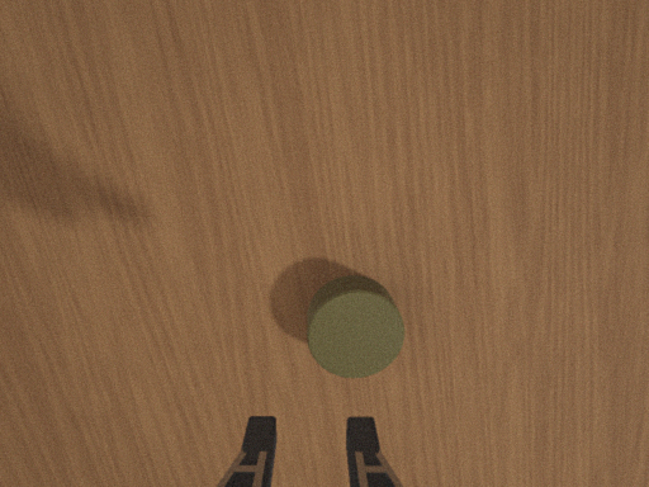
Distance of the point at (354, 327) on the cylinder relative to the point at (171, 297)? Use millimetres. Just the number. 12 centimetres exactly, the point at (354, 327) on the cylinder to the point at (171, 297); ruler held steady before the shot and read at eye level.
120
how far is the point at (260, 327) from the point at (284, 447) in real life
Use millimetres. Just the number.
99
